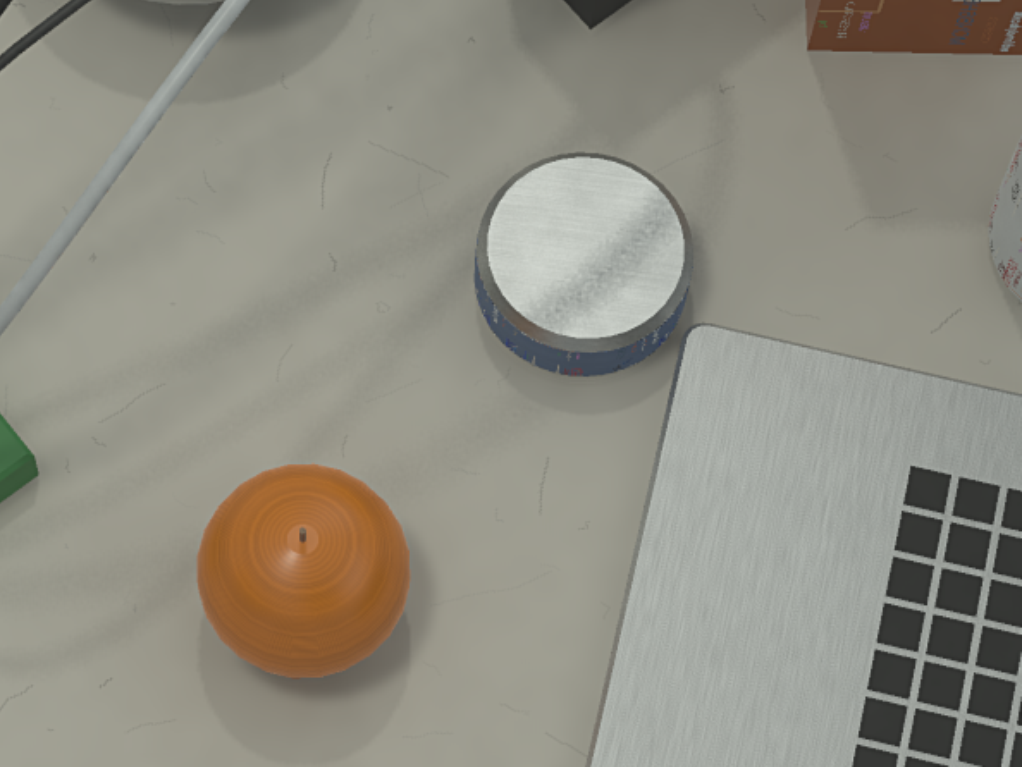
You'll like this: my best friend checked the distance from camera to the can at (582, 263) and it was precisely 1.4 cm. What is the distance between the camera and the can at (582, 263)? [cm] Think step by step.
1.4 cm can't be right, so I'll go by the picture.
True span ≈ 8.4 cm
Endpoints: (475, 264), (692, 264)
Span in the image = 692 - 475 = 217 px
Focal length ≈ 3540 px
Depth = focal length × true span / span in the image = 3540 × 8.4 / 217 = 137.0 cm
